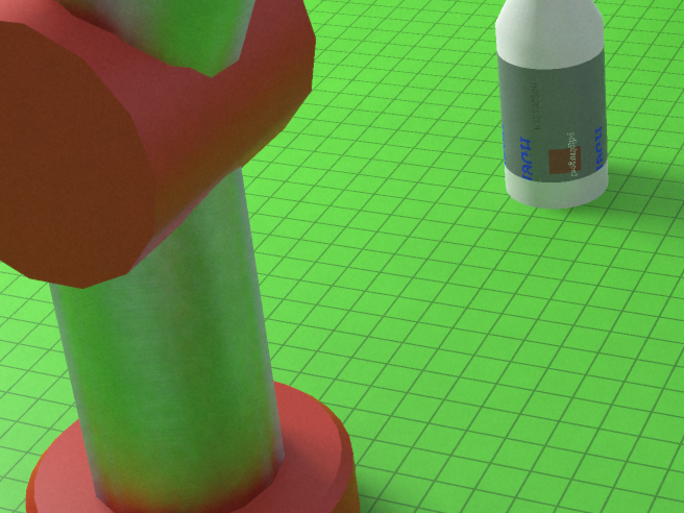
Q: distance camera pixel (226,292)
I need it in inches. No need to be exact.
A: 24 inches
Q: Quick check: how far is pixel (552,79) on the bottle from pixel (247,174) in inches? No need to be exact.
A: 7 inches
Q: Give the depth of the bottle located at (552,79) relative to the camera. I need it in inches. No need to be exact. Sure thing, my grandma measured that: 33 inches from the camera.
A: 33 inches
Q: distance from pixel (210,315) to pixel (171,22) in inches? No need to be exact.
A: 5 inches
